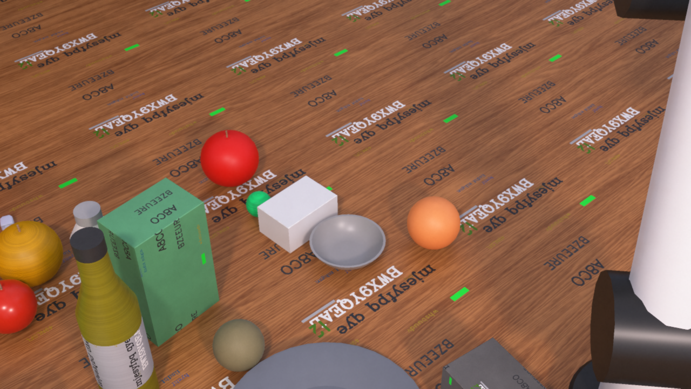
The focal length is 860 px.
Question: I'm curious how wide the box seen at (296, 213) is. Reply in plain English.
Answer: Something like 6.6 centimeters.

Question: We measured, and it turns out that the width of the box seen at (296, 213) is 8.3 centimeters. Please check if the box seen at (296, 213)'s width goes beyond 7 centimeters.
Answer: yes

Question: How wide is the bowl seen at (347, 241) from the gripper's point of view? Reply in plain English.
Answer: 11.9 centimeters

